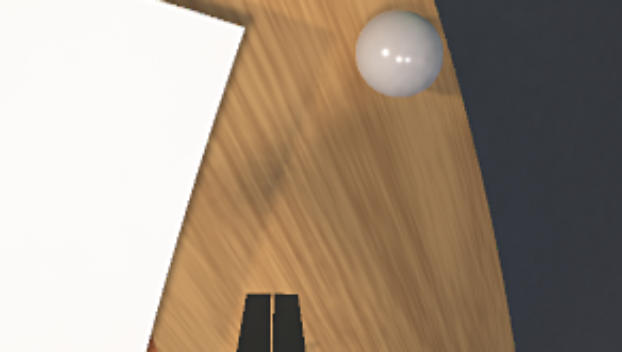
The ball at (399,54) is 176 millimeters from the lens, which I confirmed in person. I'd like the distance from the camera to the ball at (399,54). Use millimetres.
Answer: 176 millimeters, as you mentioned.
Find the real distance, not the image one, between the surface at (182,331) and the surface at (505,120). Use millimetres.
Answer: It comes to 1148 millimeters.
